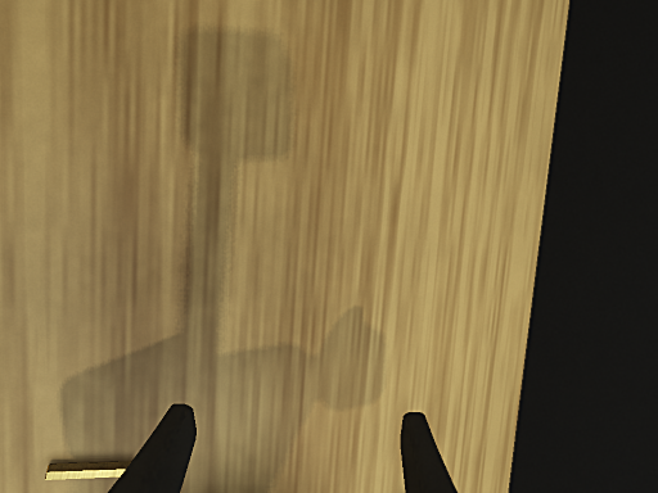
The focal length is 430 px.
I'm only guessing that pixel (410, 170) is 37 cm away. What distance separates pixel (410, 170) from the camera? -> 22.3 cm
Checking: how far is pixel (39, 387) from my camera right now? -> 16.7 cm
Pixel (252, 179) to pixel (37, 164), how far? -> 8 cm
